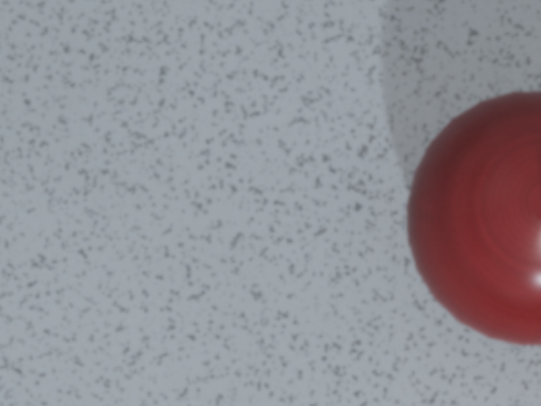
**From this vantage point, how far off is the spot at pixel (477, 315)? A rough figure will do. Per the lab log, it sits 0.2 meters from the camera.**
0.2 meters

